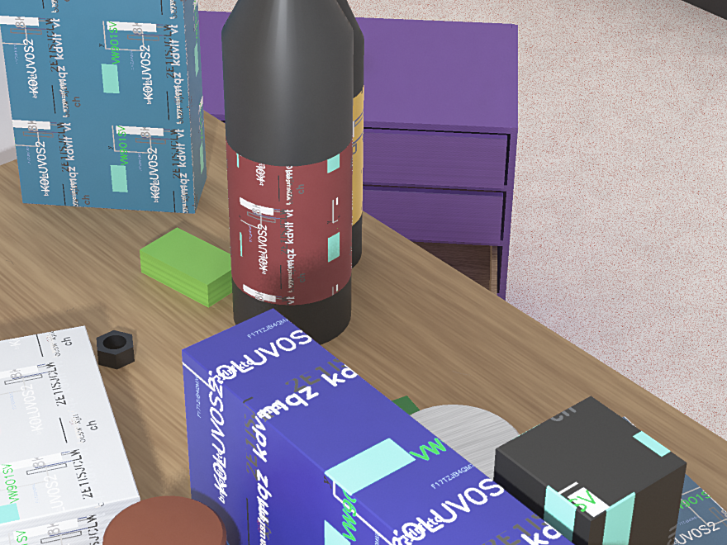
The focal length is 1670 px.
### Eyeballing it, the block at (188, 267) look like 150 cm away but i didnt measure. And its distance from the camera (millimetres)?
1256

